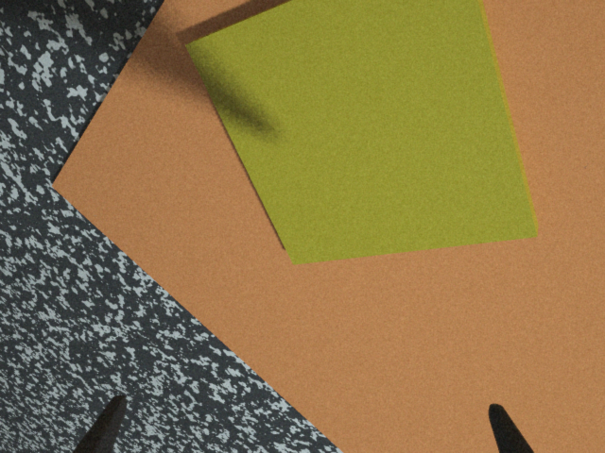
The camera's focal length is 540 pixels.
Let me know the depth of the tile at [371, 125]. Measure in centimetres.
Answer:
19.9
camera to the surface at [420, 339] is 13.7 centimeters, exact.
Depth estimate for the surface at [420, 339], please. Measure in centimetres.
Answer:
13.7
